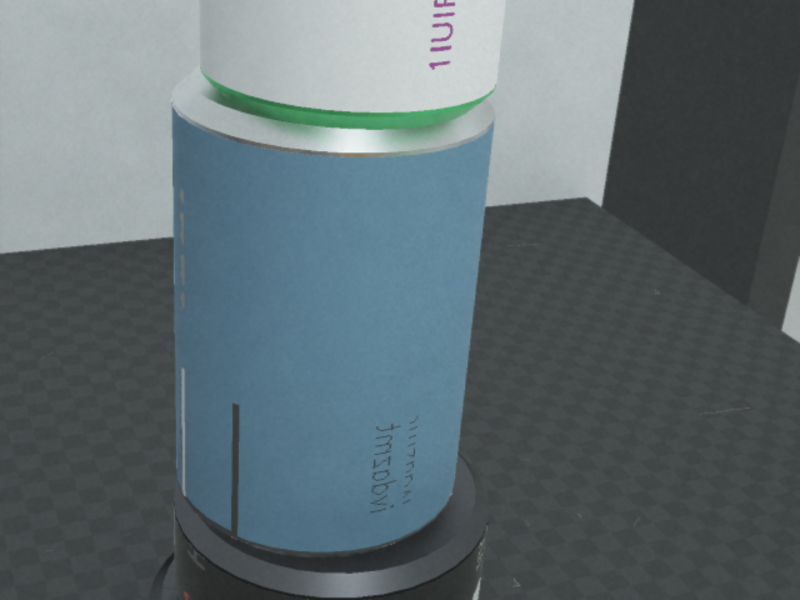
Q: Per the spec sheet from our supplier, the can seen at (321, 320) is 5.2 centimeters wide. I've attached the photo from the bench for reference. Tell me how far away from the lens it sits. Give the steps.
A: True size = 5.2 cm (from the question)
Endpoints: (174, 302), (471, 335)
Apparent size = √((471 − 174)² + (335 − 302)²) = 299 px
Focal length ≈ 1190 px
Distance from the camera = focal length × true size / apparent size = 1190 × 5.2 / 299 = 20.7 cm
